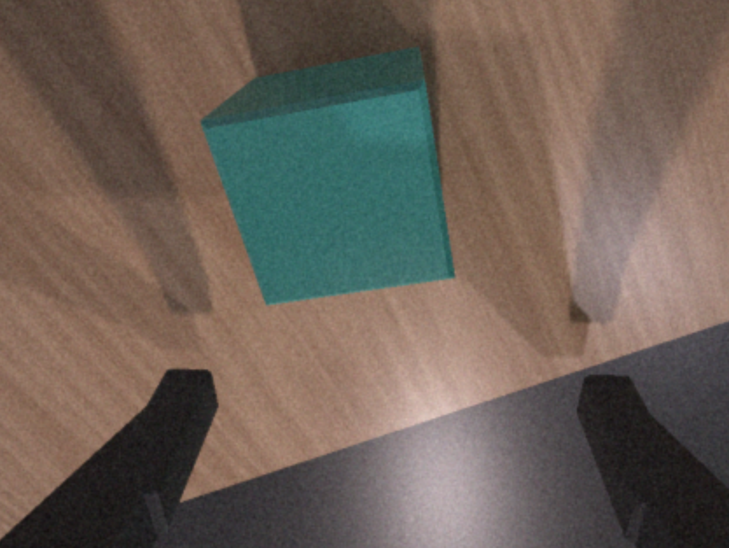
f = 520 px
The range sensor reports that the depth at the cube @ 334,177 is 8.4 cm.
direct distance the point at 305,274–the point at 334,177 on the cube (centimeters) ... 1.9
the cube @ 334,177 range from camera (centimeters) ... 8.4
